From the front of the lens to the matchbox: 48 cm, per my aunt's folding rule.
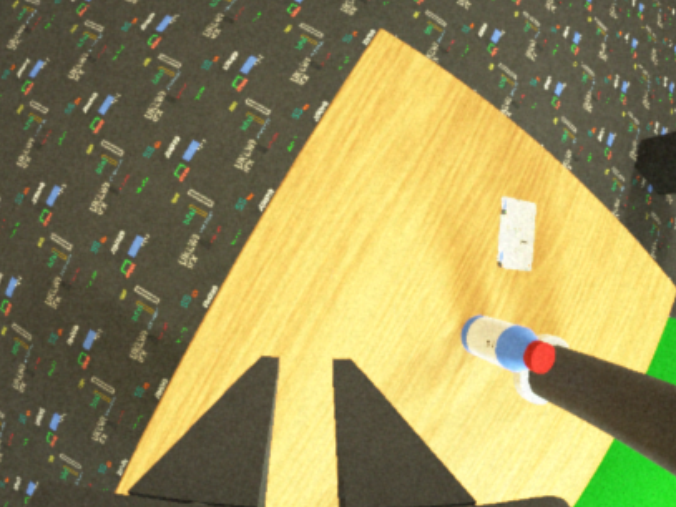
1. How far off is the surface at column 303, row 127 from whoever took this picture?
127.4 cm
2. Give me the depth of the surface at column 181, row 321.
119.8 cm
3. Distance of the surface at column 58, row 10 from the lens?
109.9 cm
